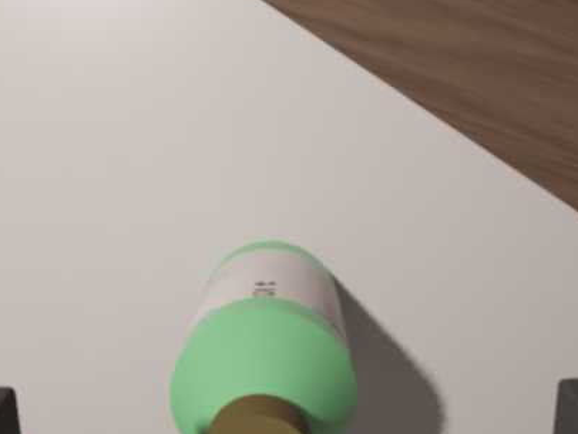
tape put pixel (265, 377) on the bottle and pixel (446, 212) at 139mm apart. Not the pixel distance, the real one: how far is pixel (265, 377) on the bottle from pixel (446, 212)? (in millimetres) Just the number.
139
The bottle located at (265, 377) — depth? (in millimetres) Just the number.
201
